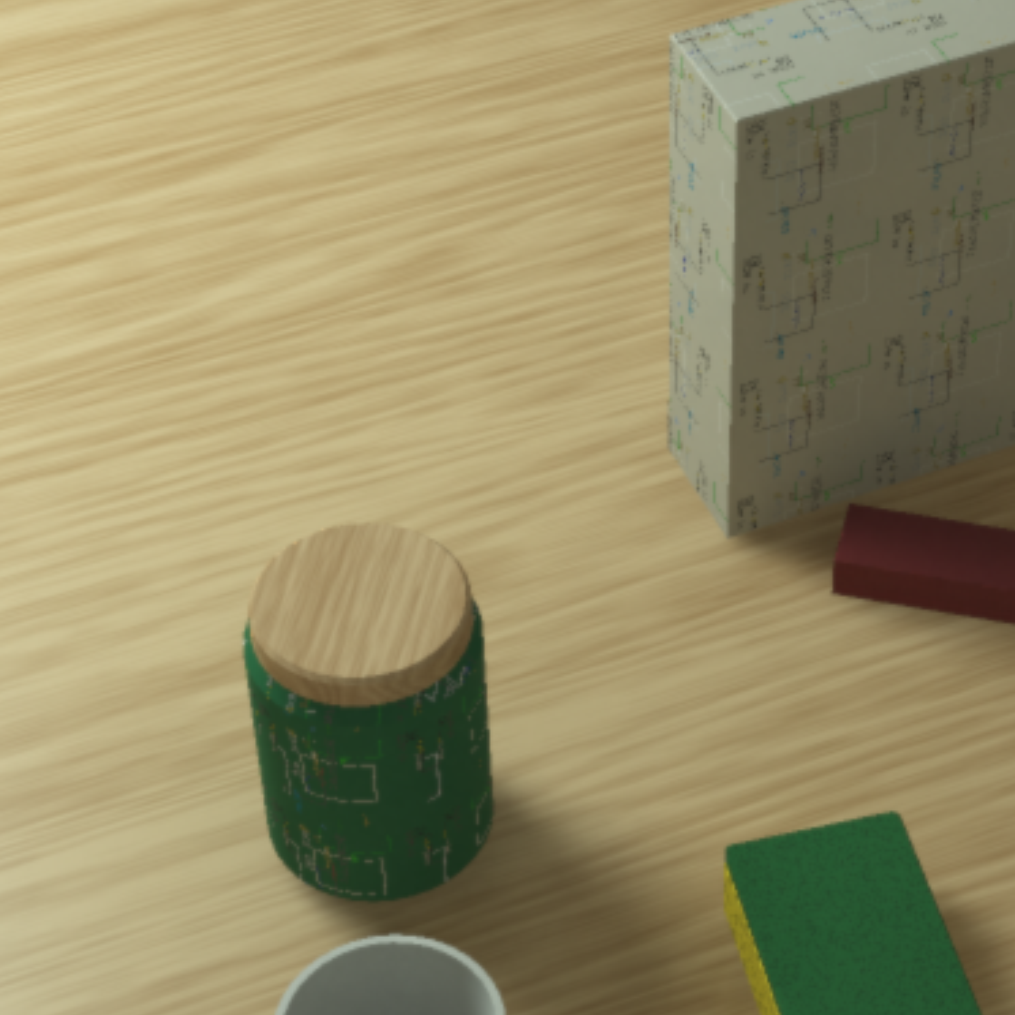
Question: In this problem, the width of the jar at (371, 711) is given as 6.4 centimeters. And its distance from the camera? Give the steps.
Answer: Physical size ≈ 6.4 cm (given)
Opposite edges: (255, 718), (486, 705)
Size in pixels = √((486 - 255)² + (718 - 705)²) = 231 px
Focal length ≈ 3120 px
Distance = focal length · physical size / size in pixels = 3120 · 6.4 / 231 = 86.4 cm
